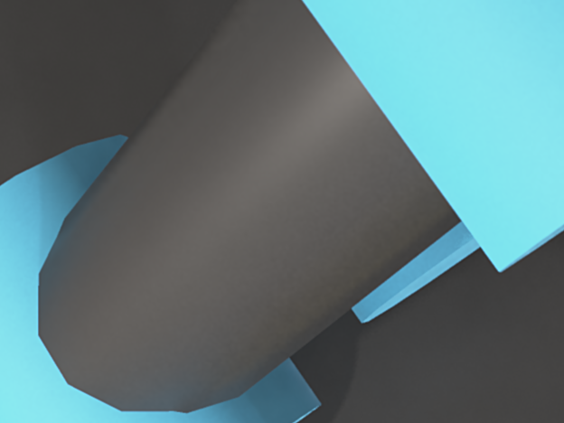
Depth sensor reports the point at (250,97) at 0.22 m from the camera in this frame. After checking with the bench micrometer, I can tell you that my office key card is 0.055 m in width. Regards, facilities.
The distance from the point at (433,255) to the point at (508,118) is 0.18 m.
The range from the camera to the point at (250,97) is 0.22 m.
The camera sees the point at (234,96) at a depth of 0.22 m.
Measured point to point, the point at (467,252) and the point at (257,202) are 0.19 m apart.
